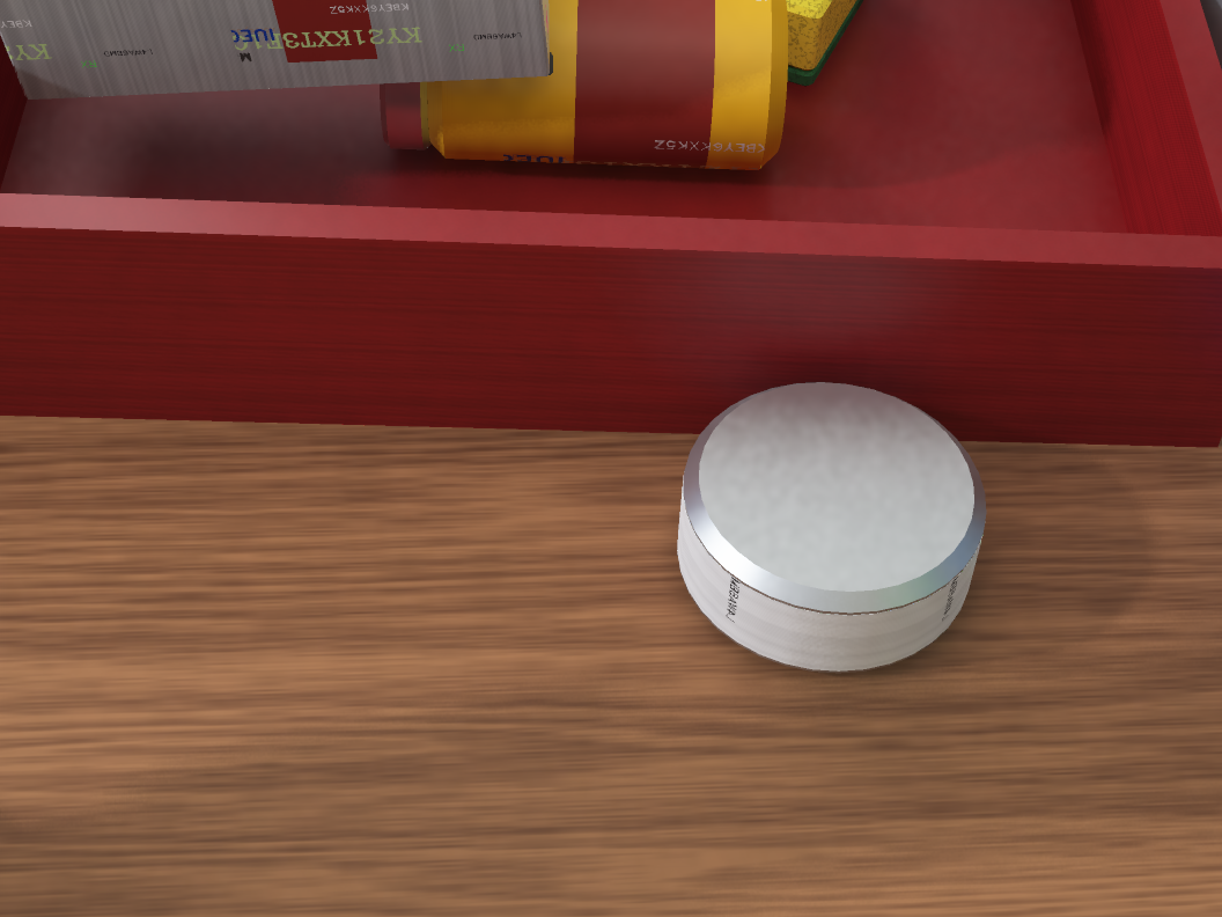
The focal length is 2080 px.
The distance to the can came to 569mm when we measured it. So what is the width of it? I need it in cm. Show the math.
Distance ~ 56.9 cm (your figure)
Endpoints: (682, 498), (976, 557)
Size in pixels = sqrt((976 - 682)**2 + (557 - 498)**2) = 300 px
Actual size = distance * size in pixels / focal length = 56.9 * 300 / 2080 = 8.2 cm
